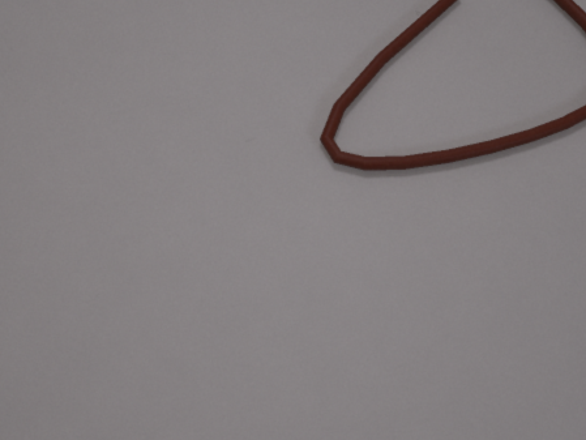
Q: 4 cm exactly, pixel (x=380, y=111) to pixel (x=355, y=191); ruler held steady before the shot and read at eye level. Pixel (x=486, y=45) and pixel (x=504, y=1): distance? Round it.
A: 3 cm
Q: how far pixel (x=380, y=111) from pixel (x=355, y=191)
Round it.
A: 4 cm
